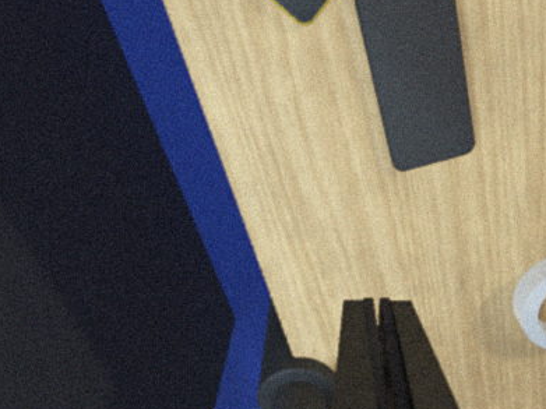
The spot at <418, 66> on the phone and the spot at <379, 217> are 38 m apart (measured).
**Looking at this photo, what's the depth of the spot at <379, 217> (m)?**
0.413 m

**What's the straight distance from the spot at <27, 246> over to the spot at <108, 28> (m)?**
0.573 m

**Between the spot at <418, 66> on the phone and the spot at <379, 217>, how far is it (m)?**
About 0.136 m, going by the photo. Is 38 m a typo?

